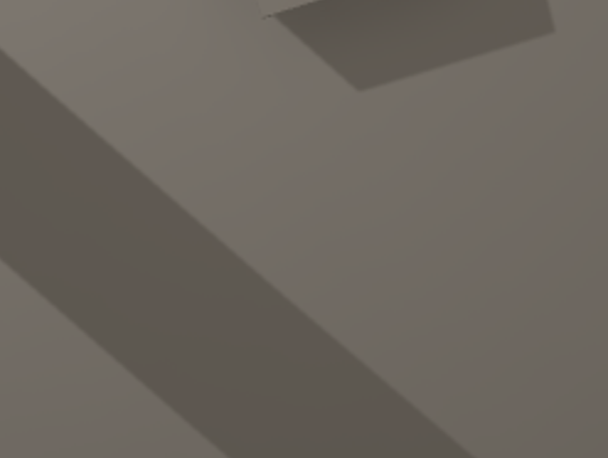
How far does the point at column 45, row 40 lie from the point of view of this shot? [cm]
Its depth is about 46.2 cm.

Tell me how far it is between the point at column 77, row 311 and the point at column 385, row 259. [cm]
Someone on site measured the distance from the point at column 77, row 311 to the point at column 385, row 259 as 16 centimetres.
I'll go with the given 16 cm.

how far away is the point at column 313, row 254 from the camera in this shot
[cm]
Depth: 49.5 cm.

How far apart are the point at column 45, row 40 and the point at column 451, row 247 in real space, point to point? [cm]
Straight line: 22.3 cm.

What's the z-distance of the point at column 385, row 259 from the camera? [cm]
That's 49.5 cm.

